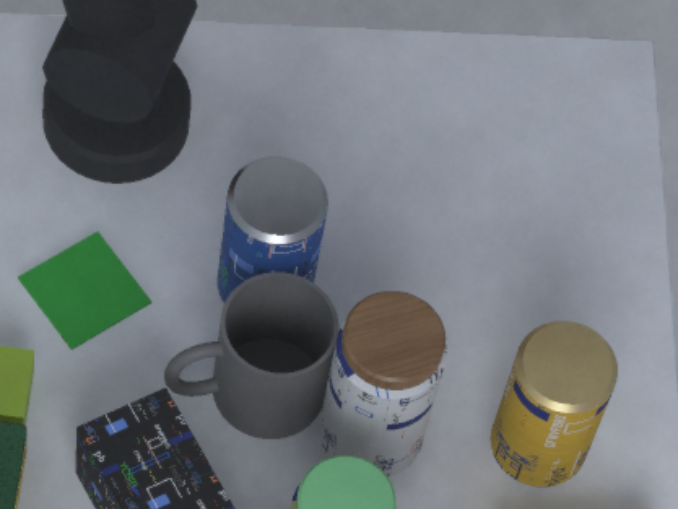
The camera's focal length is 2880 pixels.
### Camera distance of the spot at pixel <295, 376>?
6 ft

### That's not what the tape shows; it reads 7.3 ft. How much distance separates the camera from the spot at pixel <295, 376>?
7.3 ft

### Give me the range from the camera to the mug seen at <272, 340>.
7.7 ft

